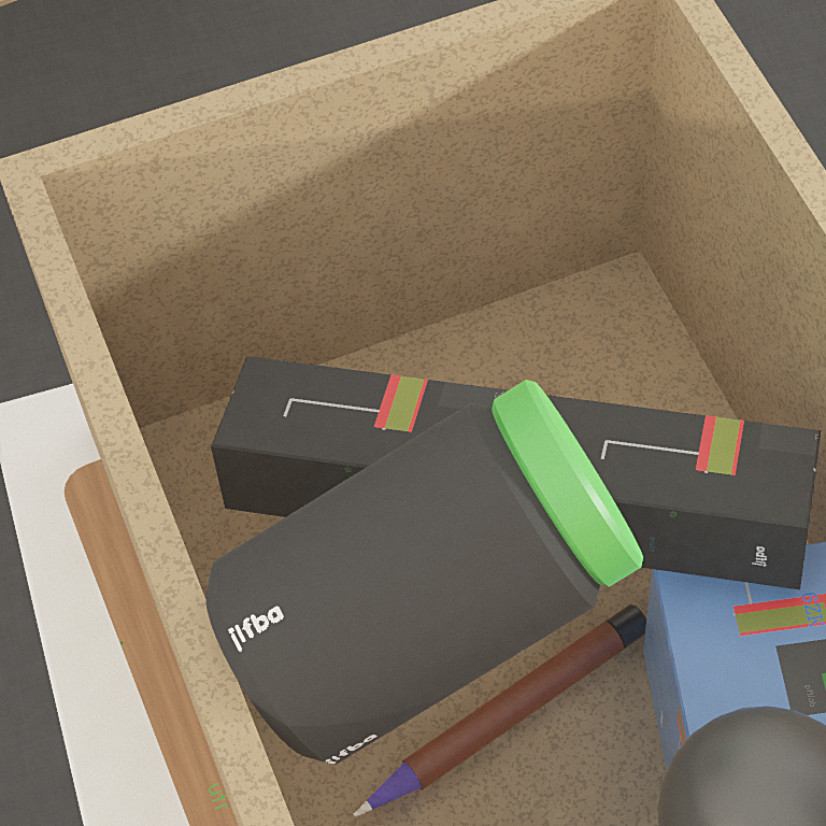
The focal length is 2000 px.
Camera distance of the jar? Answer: about 572 millimeters
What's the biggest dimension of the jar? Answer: about 120 millimeters
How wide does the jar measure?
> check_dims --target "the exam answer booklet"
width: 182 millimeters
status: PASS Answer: about 70 millimeters
